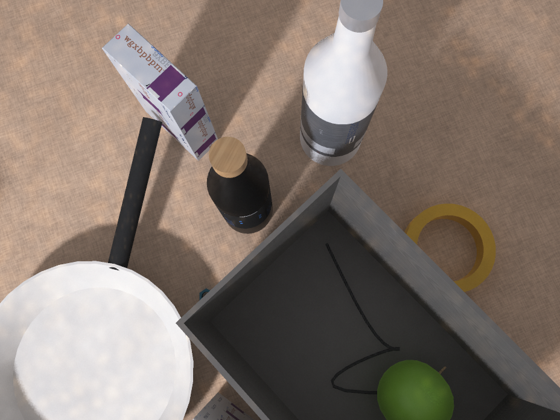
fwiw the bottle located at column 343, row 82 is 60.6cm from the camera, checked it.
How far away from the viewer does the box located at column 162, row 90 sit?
About 67.2cm
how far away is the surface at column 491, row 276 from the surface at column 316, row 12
About 50.7cm
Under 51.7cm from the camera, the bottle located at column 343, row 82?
No
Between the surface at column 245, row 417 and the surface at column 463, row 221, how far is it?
About 42.7cm
